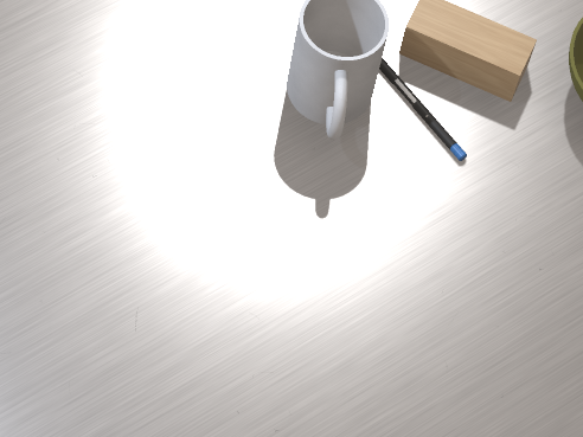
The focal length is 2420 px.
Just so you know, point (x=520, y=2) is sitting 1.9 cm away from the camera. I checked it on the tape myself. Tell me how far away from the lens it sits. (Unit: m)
That 1.9 cm doesn't fit this picture. I'd estimate 1.95 metres.
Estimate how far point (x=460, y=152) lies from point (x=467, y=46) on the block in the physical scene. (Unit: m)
roughly 0.08 metres
